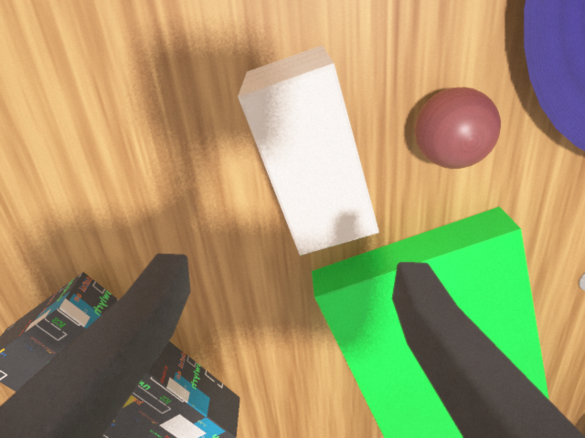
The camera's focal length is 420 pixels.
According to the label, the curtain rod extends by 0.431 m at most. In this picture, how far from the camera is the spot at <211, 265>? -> It's about 0.292 m away.
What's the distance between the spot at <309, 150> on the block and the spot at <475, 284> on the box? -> Somewhere around 0.152 m.
